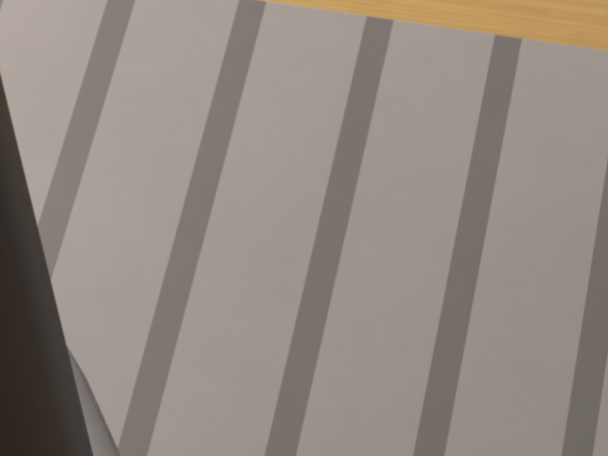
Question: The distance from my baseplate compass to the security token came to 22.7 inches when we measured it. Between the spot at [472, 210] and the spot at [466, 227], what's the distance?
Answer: It's about 0.3 inches.

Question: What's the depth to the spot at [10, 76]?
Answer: It's about 45.9 inches away.

